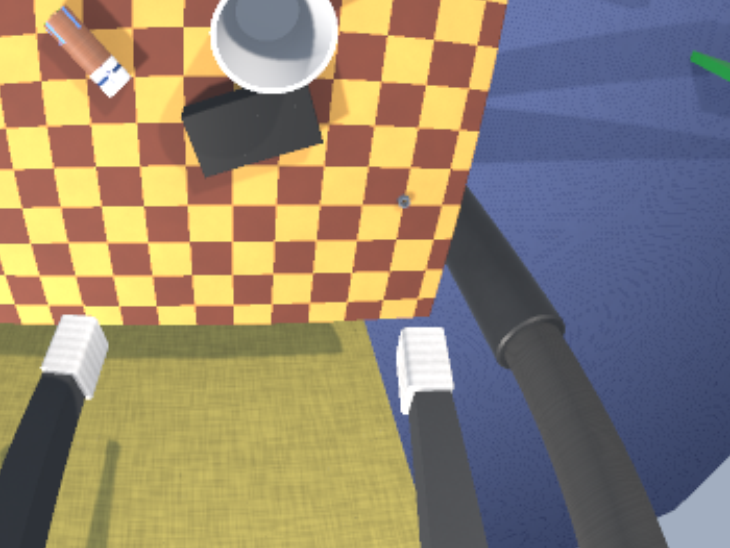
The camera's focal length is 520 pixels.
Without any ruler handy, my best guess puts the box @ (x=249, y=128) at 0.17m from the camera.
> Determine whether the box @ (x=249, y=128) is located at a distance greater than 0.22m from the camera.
yes
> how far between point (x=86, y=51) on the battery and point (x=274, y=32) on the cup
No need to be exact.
about 0.13m
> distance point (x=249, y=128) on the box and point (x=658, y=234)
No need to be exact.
about 1.8m
